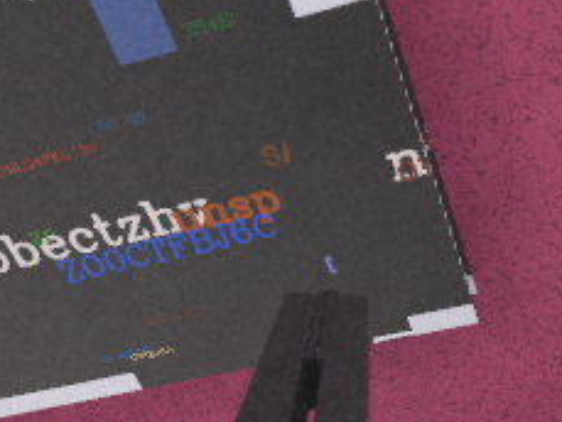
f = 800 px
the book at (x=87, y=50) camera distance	17cm
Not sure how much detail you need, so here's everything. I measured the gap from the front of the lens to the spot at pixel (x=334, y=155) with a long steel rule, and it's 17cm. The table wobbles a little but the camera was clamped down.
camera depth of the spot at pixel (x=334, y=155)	17cm
